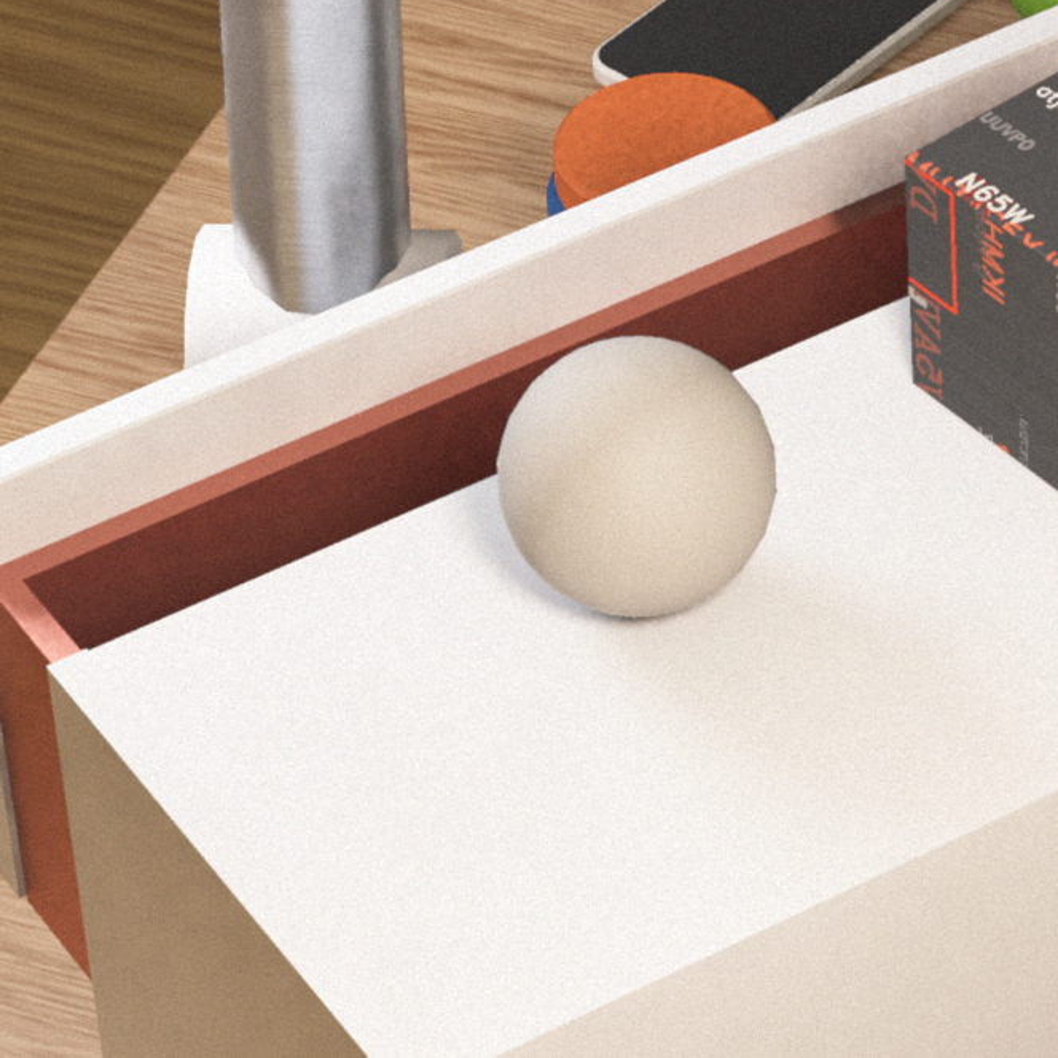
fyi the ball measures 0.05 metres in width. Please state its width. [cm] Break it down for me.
True size ≈ 5.0 cm (given)
Answer: 5.0 cm
